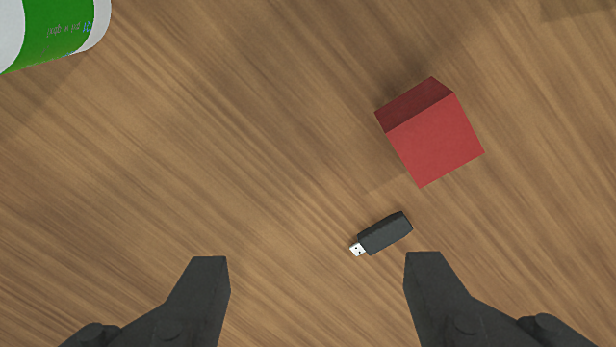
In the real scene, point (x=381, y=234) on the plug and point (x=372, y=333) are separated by 0.081 m, point to point.
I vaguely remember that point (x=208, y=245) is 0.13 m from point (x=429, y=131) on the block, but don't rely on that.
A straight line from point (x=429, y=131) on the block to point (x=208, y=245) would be 0.135 m long.
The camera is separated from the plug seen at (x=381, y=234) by 0.21 m.
